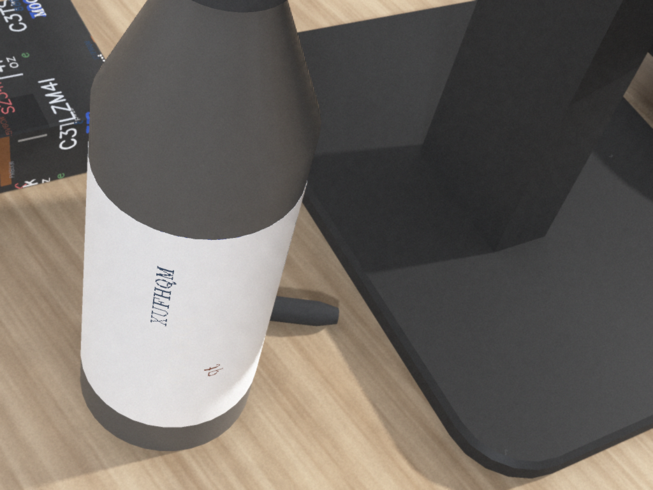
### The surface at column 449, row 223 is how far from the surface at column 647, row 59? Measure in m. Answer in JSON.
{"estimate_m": 0.179}

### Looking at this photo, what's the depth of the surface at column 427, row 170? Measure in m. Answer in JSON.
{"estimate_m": 0.41}

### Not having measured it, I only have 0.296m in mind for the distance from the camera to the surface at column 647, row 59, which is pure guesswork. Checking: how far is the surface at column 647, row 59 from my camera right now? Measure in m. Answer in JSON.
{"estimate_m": 0.507}

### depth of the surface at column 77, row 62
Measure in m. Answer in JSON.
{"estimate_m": 0.382}

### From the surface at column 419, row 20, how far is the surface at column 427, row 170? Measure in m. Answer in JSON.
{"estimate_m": 0.096}

